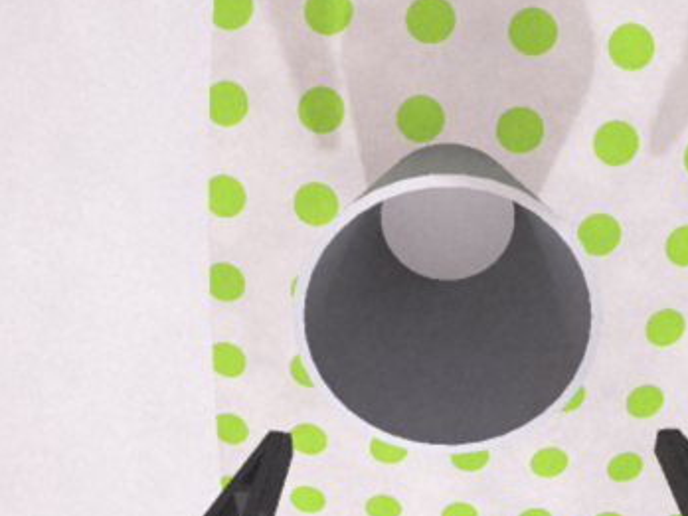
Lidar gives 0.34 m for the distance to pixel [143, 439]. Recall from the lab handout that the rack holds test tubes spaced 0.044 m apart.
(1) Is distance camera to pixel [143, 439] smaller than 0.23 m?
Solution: Nope
